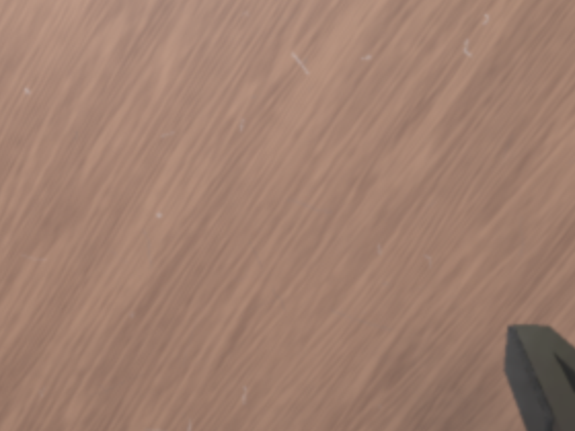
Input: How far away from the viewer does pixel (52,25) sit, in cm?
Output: 41.4 centimeters
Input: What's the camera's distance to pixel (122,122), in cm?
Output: 43.3 centimeters
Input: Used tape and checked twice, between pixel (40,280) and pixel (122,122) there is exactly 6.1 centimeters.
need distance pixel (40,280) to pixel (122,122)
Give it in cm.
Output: 6.1 centimeters
